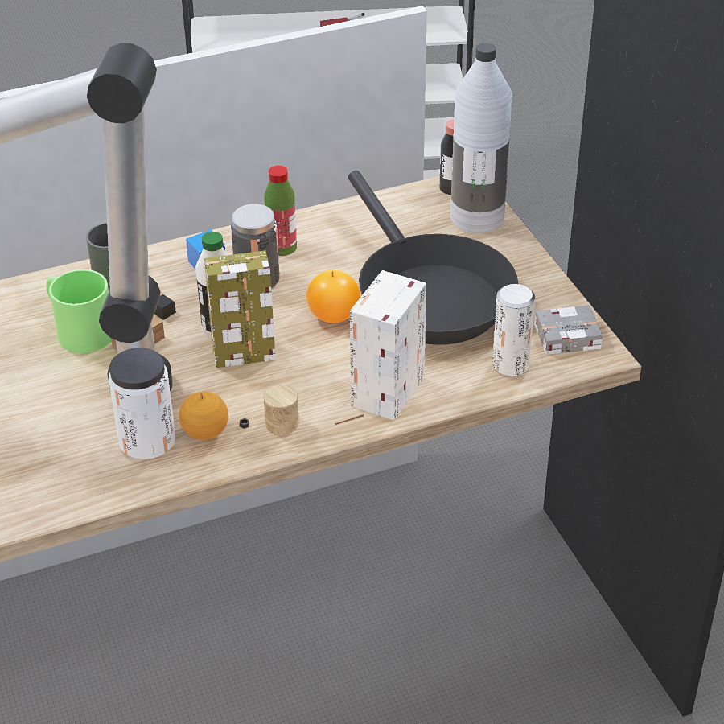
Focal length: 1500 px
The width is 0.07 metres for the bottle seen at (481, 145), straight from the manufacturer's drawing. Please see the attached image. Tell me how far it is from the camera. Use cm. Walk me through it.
Physical size = 7.0 cm (as stated)
Opposite edges: (454, 136), (508, 138)
Apparent size = √((508 − 454)² + (138 − 136)²) = 54 px
Distance = focal length × physical size ÷ apparent size = 1500 × 7.0 ÷ 54 = 194.4 cm
